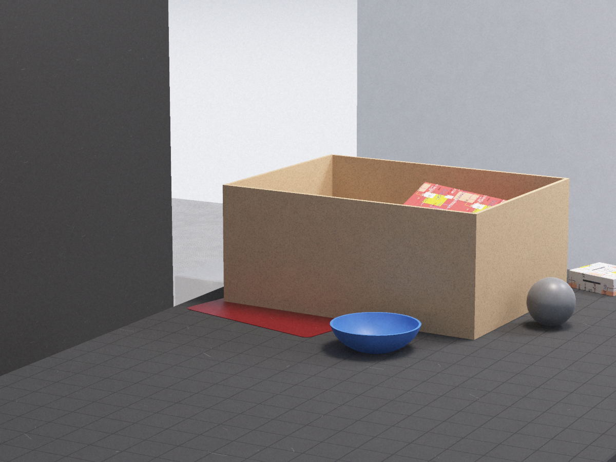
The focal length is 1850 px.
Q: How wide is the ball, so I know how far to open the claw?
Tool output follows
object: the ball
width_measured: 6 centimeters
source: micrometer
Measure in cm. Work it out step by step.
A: Physical size ≈ 6.0 cm (given)
So the width is 6.0 cm.
